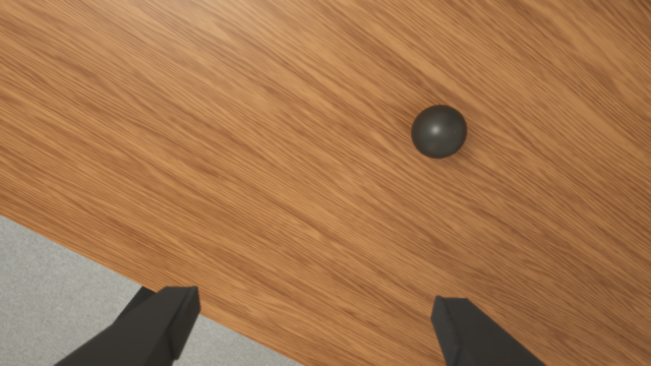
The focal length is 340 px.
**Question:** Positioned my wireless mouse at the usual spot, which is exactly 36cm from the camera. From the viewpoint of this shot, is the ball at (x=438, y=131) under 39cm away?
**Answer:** Yes.

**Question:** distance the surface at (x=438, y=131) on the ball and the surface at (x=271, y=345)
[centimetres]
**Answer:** 30

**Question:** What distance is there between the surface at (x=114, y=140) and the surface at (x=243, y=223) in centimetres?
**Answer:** 14

